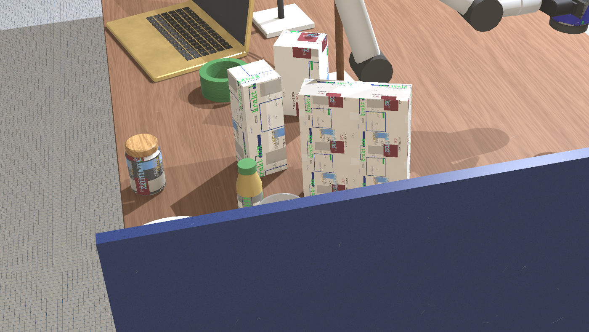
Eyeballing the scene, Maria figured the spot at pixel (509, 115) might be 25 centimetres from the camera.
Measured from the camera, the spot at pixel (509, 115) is 175 centimetres away.
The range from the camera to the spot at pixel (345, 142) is 147 centimetres.
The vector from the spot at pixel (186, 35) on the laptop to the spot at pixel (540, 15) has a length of 83 centimetres.
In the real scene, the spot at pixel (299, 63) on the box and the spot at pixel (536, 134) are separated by 47 centimetres, point to point.
